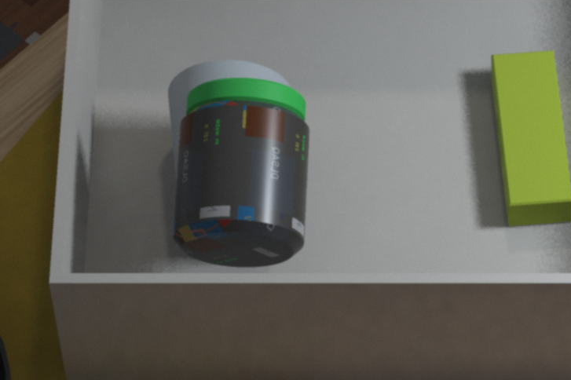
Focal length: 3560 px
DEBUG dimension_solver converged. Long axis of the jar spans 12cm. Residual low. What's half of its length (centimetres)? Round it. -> 6cm
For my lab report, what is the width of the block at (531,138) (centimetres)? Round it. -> around 4cm
